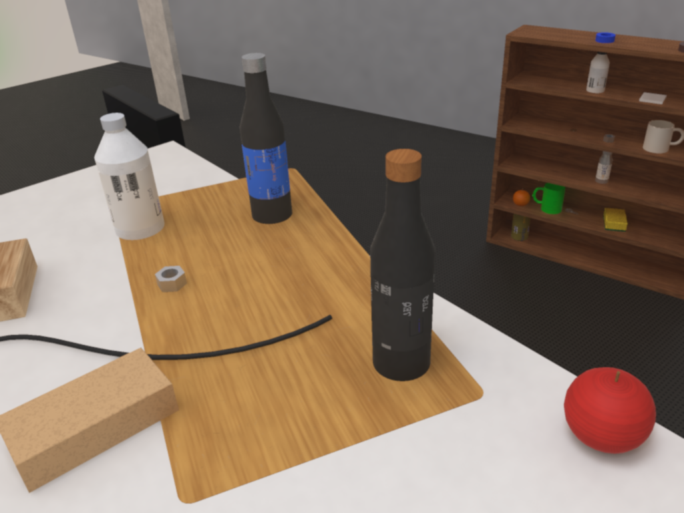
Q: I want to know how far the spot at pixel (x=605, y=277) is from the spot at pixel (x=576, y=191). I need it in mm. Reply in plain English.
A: Approximately 340 millimeters.
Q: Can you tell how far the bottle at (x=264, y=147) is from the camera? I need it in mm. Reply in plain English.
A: The depth is 843 millimeters.
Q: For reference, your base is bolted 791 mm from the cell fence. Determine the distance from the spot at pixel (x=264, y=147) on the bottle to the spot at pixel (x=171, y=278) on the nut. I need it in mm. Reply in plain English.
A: approx 215 millimeters
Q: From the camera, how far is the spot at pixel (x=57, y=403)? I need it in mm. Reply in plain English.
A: Estimated at 576 millimeters.
